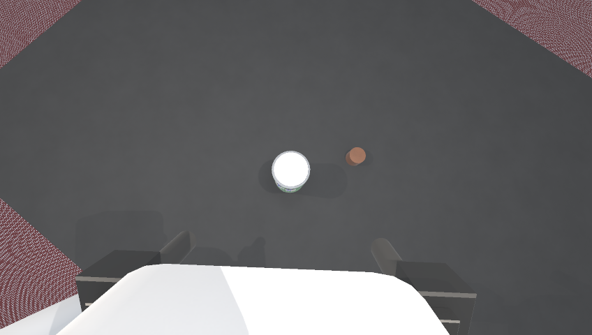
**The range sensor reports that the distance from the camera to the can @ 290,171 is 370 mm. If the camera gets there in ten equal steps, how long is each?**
37 mm

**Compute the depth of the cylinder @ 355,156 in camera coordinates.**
474 mm

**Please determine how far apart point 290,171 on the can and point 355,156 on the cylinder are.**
177 mm

